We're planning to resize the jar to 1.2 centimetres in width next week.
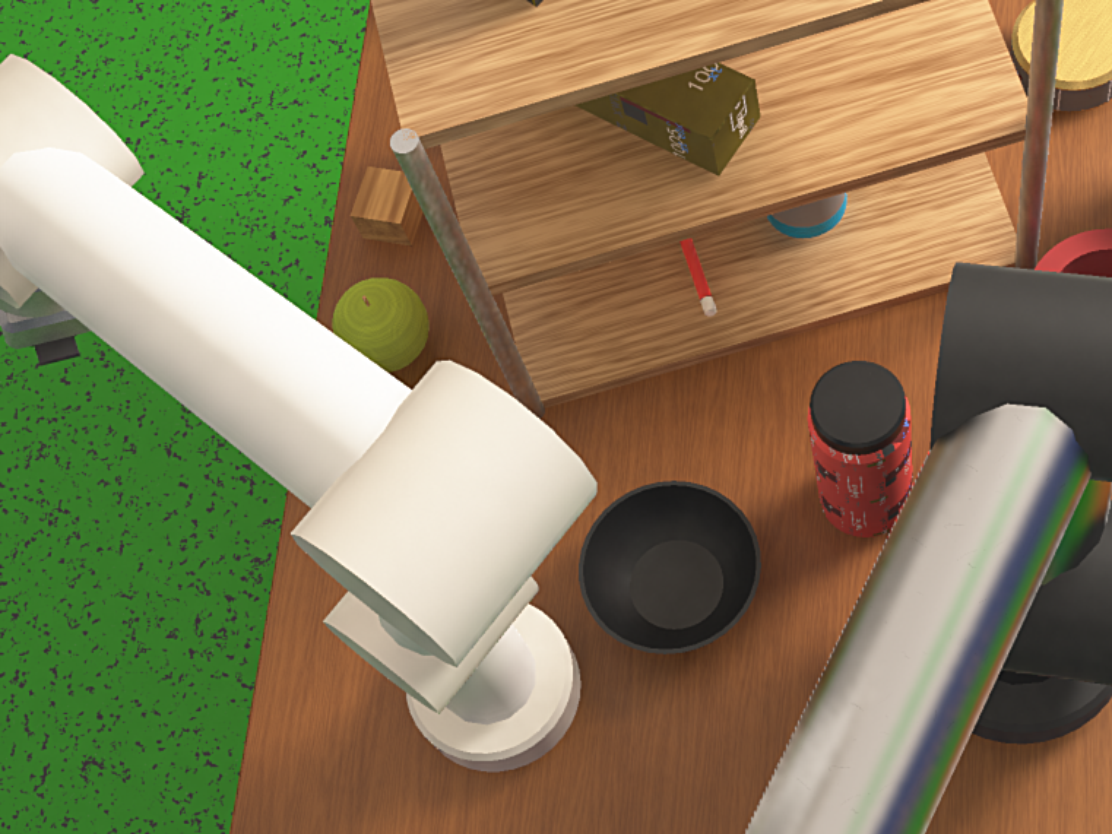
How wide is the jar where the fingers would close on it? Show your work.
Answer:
Depth ≈ 108.4 cm
Edge pixels: (813, 450), (911, 447)
Size in pixels = √((911 - 813)² + (450 - 447)²) = 98 px
Focal length ≈ 1840 px
Physical size = depth · size in pixels / focal length = 108.4 · 98 / 1840 = 5.8 cm
